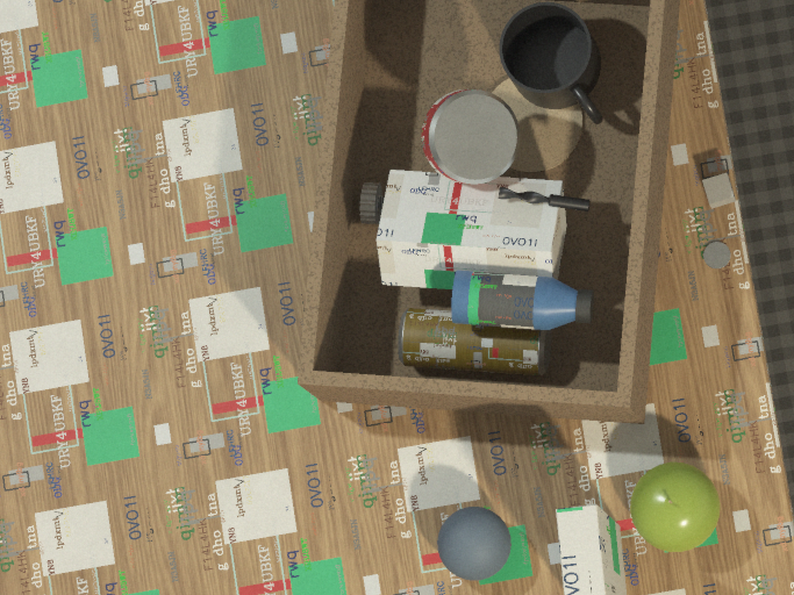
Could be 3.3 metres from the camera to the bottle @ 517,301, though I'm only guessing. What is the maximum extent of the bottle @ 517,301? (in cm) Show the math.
Distance ≈ 411.6 cm
Endpoints: (453, 296), (593, 306)
Apparent span = sqrt((593 - 453)^2 + (306 - 296)^2) = 140 px
Focal length ≈ 4610 px
Physical span = distance * apparent span / focal length = 411.6 * 140 / 4610 = 12.5 cm
